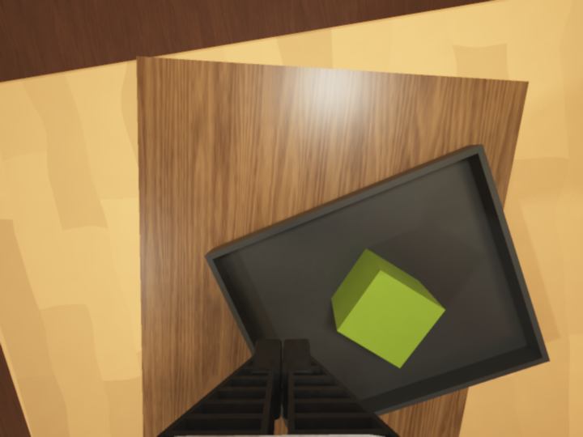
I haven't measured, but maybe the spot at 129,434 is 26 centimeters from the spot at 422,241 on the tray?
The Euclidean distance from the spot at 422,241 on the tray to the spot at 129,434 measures 28.4 centimeters.
